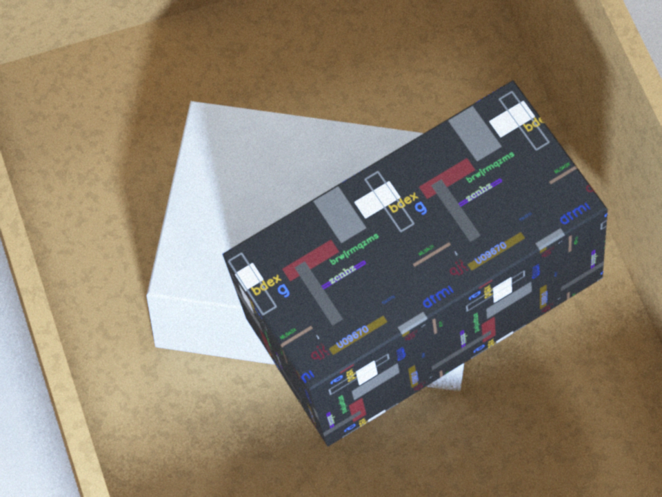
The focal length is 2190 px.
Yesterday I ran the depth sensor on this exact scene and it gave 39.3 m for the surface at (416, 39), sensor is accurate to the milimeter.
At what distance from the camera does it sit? That 39.3 m doesn't fit this picture. I'd estimate 39.3 inches.
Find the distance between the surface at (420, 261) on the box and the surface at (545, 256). Looks like 1.9 inches.
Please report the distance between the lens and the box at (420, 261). Depth: 31.8 inches.
